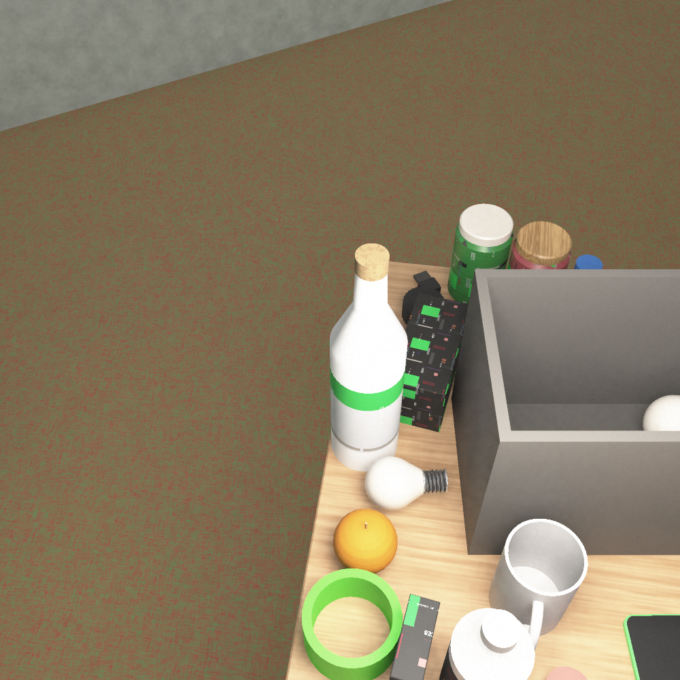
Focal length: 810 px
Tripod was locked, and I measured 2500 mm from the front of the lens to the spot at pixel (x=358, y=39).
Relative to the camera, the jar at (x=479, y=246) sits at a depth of 756 mm.
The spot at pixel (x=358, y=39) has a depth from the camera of 2500 mm.
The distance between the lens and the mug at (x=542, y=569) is 636 mm.
